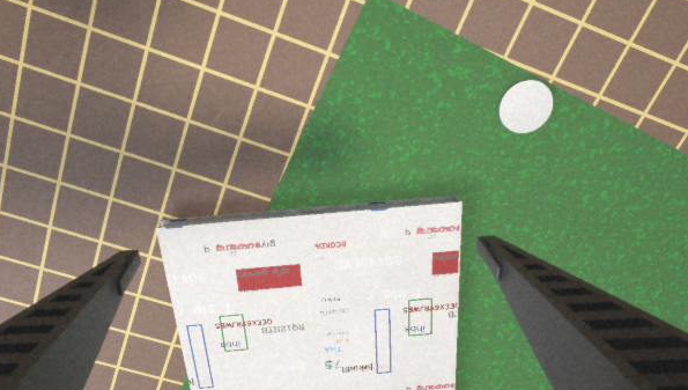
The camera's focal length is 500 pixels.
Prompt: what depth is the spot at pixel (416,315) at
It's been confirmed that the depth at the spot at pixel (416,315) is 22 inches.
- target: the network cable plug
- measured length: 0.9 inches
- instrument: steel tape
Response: The camera is 22 inches from the spot at pixel (416,315).

